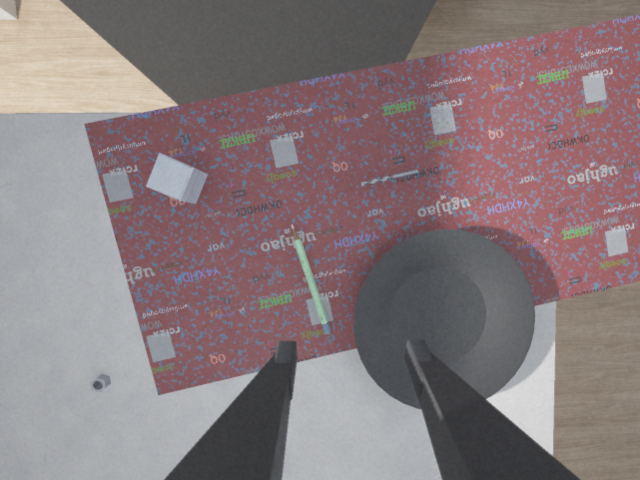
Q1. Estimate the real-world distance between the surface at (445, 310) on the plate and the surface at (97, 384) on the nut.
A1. 34.8 cm

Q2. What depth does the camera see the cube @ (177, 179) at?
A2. 22 cm

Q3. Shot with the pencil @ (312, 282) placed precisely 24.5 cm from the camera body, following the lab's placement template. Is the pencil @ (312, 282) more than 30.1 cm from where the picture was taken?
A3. No

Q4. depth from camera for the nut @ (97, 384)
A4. 25.2 cm

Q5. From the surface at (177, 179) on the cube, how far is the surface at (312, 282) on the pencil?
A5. 14.5 cm

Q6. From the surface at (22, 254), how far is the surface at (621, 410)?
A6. 218.8 cm

